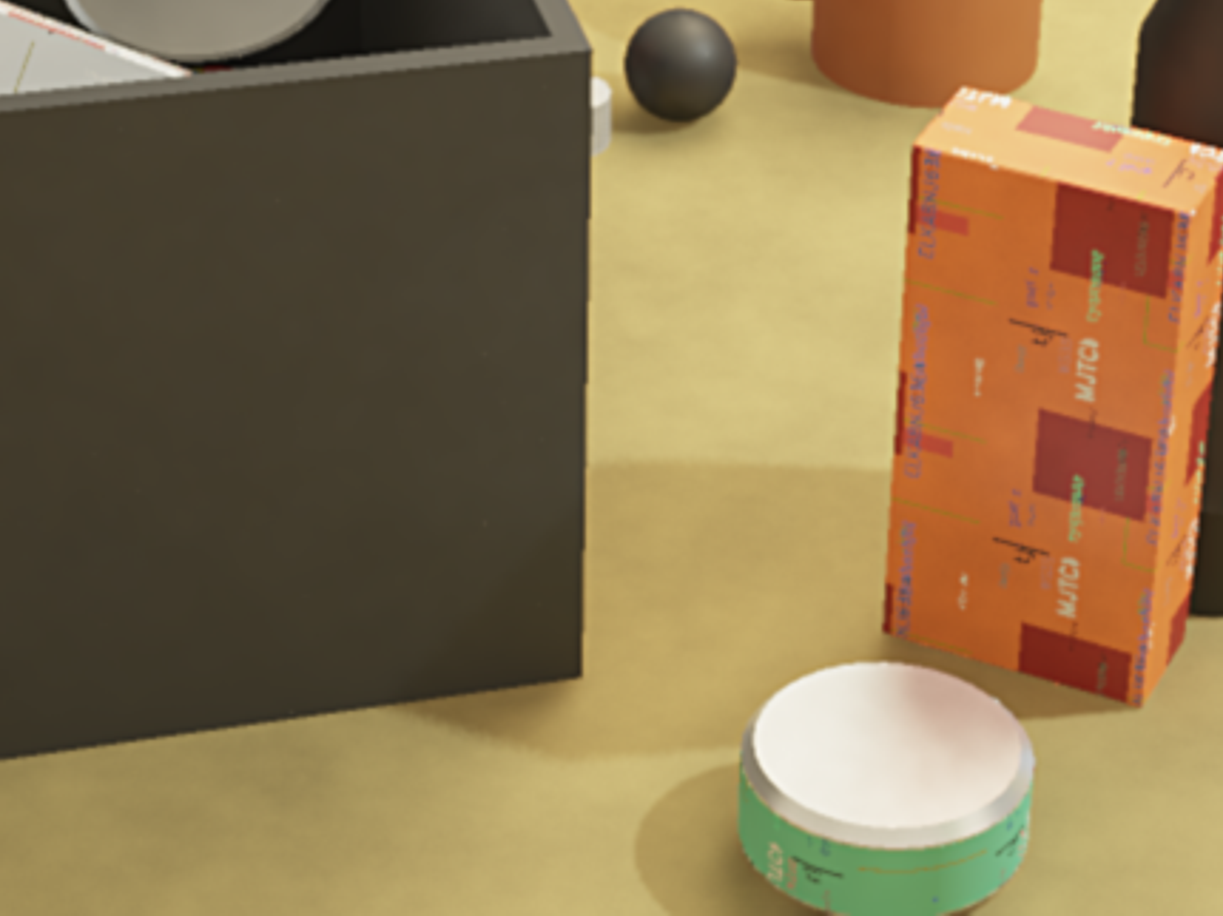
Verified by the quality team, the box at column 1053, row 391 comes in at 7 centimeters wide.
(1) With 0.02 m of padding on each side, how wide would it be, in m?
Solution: 0.11 m.
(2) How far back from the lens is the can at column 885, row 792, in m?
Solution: About 0.94 m.
